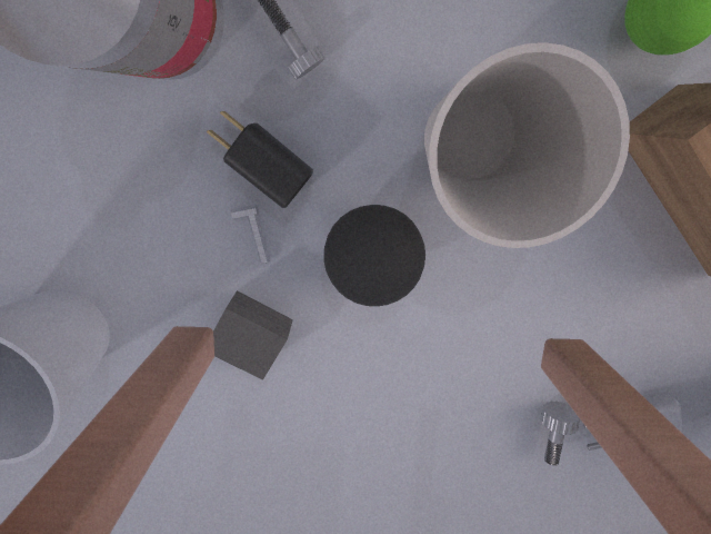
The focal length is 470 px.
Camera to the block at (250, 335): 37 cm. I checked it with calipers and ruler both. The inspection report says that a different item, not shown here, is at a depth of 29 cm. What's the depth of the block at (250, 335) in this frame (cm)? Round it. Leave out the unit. 37
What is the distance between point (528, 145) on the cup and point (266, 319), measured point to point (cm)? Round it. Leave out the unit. 24
